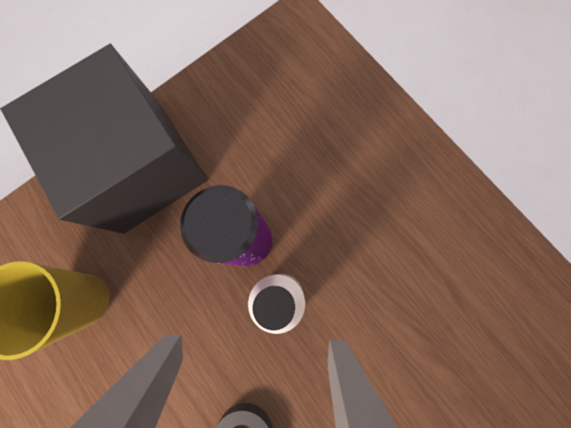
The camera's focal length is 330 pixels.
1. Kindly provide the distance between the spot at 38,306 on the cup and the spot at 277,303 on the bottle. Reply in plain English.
approx 0.249 meters
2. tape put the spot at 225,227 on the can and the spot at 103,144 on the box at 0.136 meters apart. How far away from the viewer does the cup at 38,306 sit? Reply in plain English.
The camera is 0.316 meters from the cup at 38,306.
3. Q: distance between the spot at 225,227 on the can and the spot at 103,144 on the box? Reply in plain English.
It's 0.136 meters.
